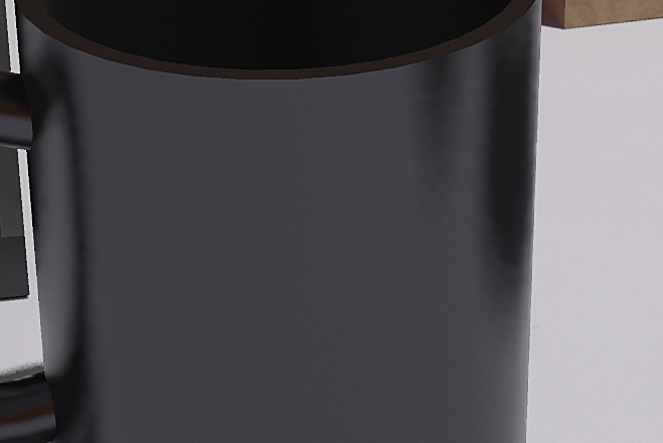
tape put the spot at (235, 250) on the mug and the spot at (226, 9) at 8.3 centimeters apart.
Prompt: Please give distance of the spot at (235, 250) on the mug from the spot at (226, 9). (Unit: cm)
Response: 8.3 centimeters

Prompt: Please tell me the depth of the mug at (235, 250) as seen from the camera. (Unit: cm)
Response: 34.5 centimeters

